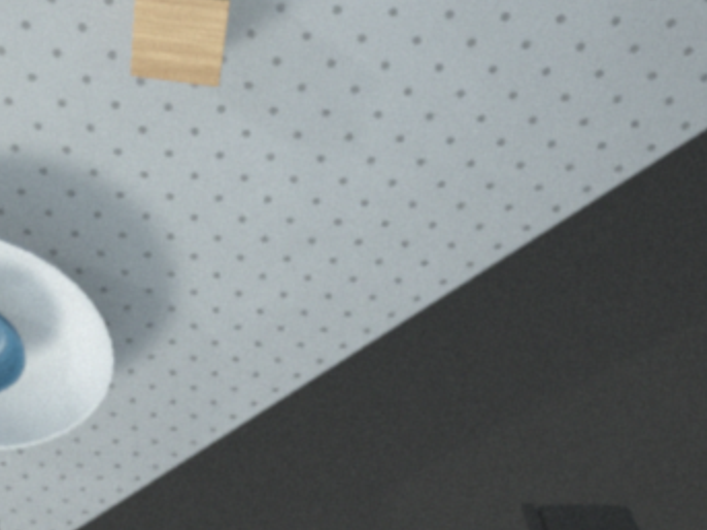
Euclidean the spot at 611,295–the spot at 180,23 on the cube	56.2 cm.
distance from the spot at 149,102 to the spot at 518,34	20.3 cm.
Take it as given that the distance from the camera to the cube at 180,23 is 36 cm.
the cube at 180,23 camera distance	36 cm.
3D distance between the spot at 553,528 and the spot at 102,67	37 cm.
